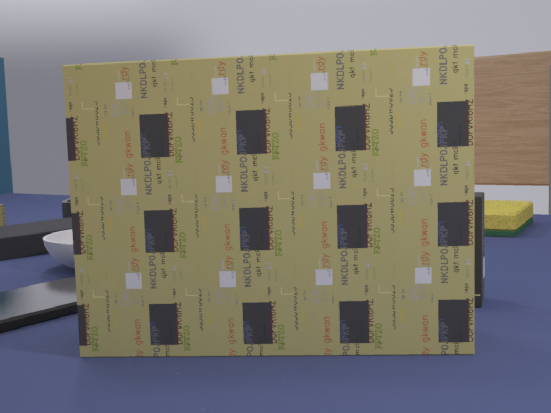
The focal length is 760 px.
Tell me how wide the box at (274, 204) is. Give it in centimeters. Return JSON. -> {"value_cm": 21.1}
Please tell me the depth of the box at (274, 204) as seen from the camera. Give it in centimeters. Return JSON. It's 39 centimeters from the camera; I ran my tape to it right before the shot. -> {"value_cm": 39}
